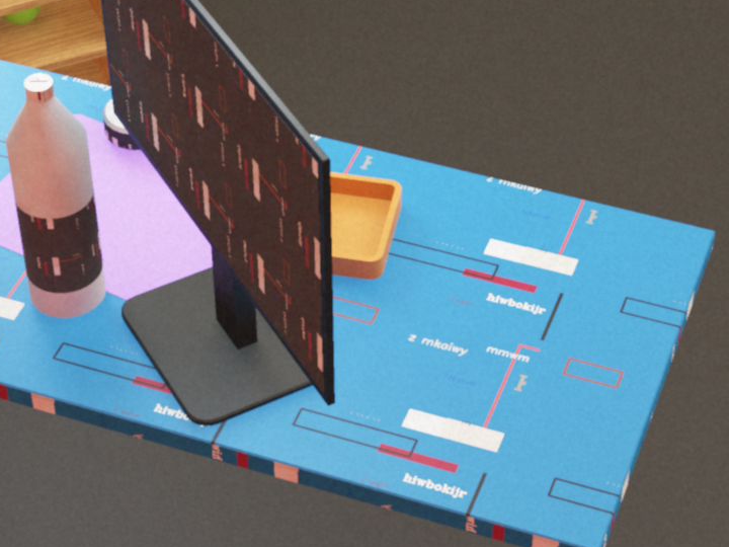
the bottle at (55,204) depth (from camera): 7ft.
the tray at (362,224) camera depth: 8ft.
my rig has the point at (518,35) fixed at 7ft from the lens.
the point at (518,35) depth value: 7ft.
